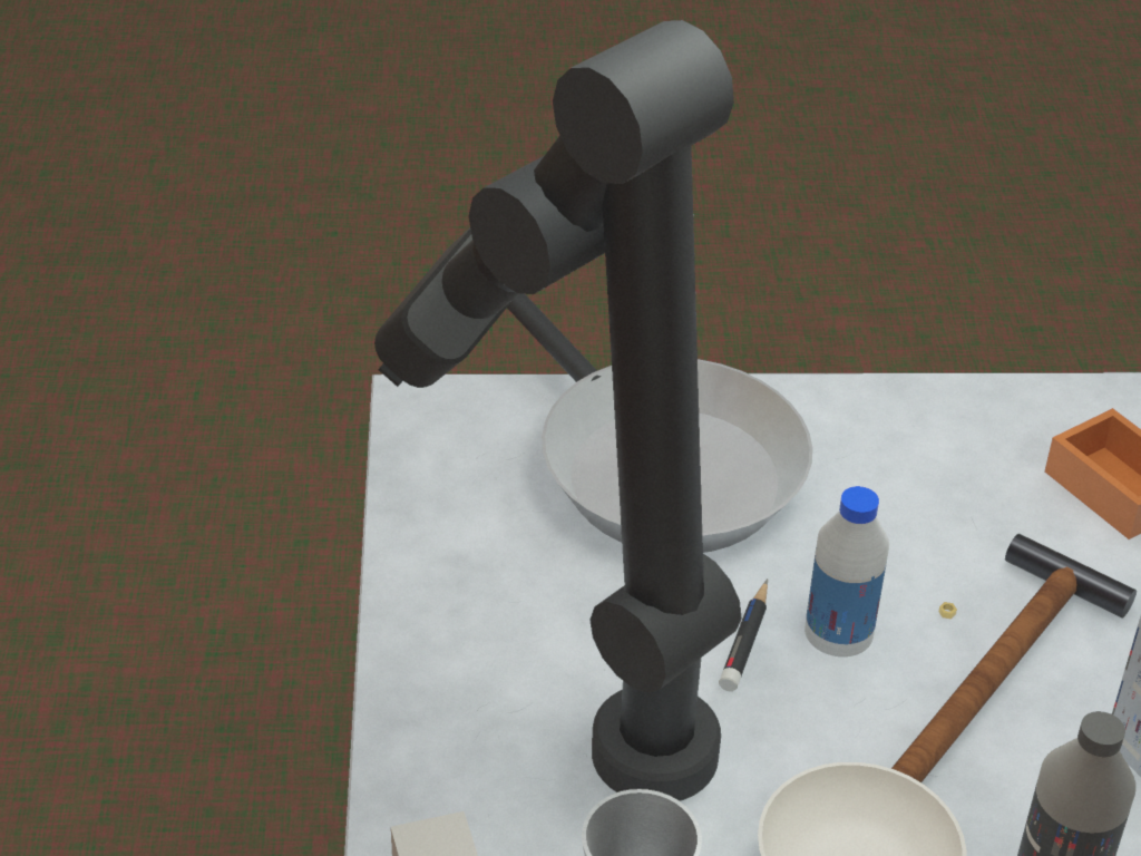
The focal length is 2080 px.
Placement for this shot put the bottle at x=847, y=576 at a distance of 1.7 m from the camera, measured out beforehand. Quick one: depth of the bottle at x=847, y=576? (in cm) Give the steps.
Distance from the camera ≈ 170.0 cm (as stated)
So the depth is 170.0 cm.
